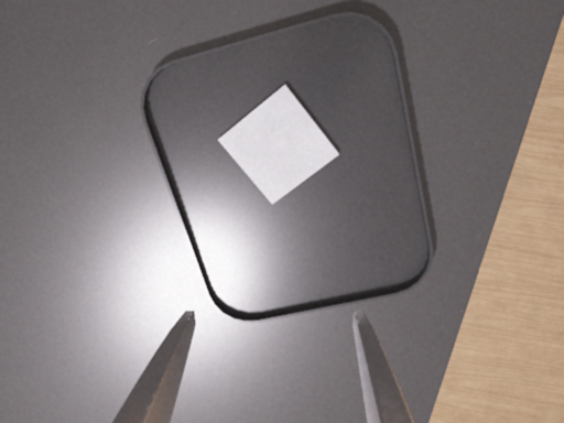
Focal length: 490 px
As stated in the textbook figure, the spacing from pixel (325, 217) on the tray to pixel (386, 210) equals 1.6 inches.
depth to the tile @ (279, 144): 12.3 inches
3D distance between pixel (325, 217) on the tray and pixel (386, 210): 1.6 inches
